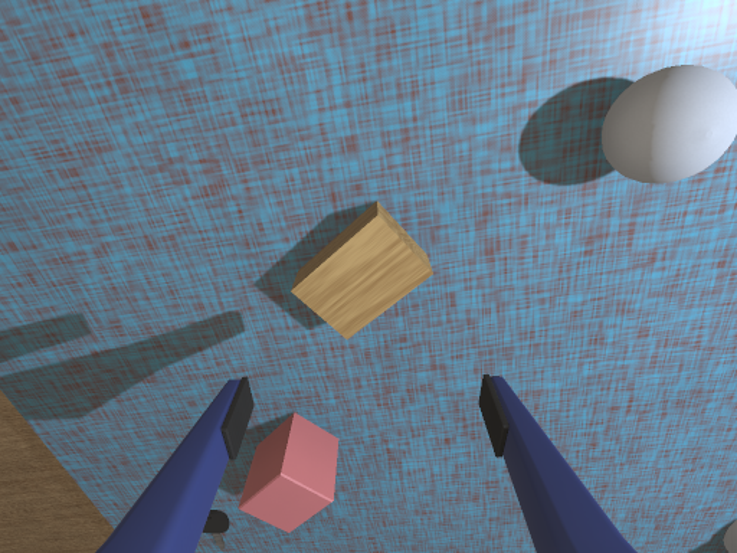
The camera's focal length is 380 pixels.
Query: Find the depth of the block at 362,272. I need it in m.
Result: 0.177 meters.
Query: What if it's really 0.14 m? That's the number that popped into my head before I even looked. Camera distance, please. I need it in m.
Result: 0.177 meters.
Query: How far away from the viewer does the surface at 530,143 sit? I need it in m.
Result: 0.172 meters.
